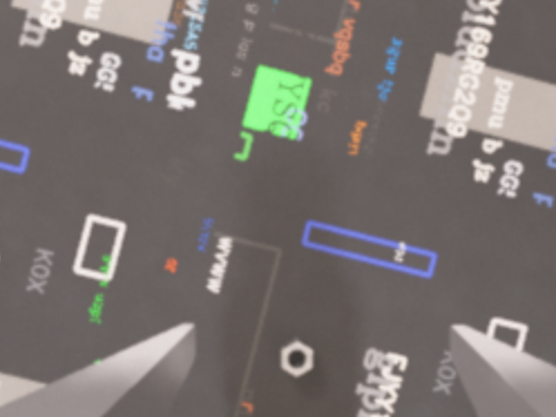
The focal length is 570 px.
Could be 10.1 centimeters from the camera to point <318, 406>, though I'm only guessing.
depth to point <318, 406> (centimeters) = 26.3
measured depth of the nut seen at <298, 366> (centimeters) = 25.7
